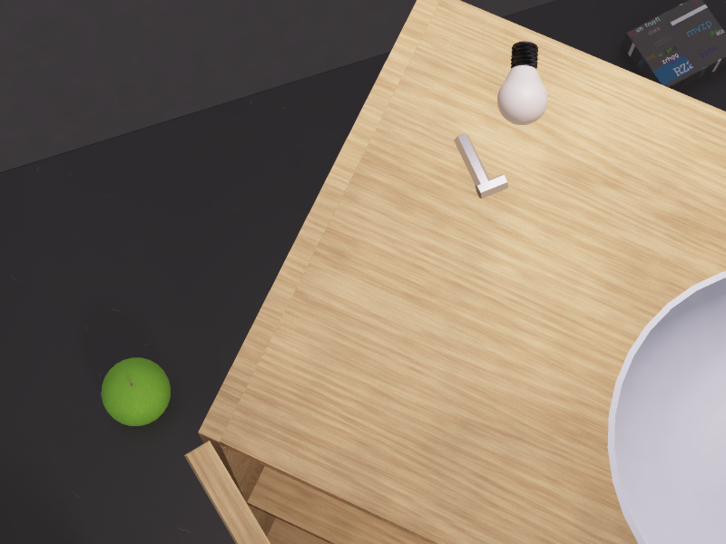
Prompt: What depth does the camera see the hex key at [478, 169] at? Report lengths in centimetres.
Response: 72.3 cm

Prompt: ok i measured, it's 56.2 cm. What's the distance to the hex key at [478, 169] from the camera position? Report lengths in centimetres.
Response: 56.2 cm

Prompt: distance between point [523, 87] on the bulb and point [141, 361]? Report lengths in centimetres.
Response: 51.8 cm

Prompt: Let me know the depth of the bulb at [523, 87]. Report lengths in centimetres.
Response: 55.7 cm

